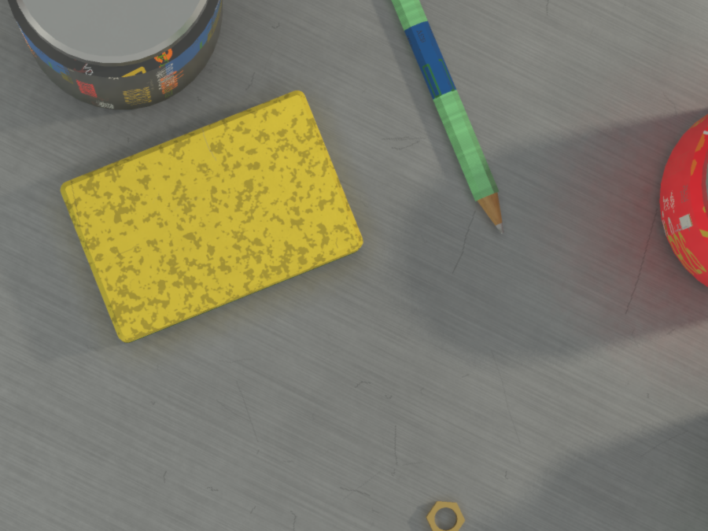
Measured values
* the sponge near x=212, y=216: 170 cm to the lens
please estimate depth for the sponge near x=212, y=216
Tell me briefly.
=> From what you told me, 170 cm.
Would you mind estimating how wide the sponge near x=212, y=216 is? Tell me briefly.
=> 9 cm wide.
